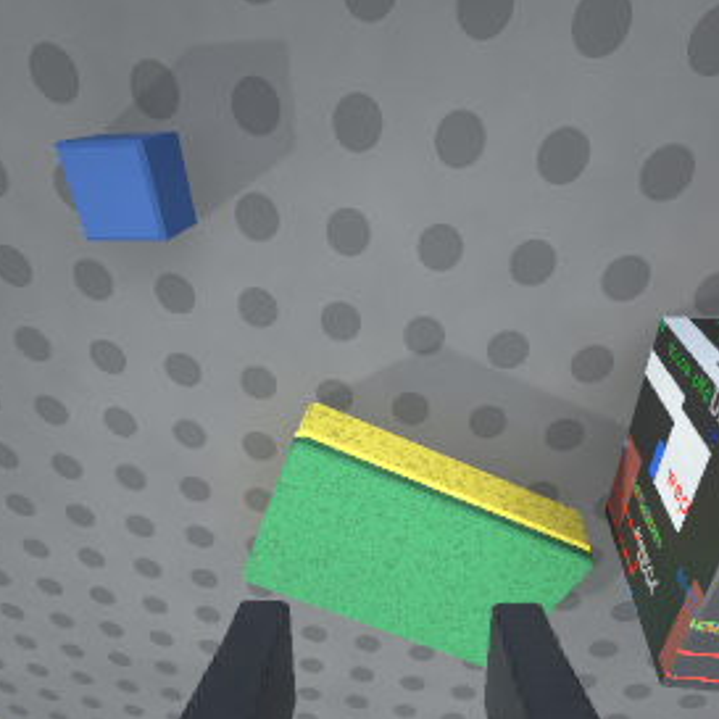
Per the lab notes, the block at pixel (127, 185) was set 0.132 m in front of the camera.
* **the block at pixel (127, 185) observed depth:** 0.132 m.
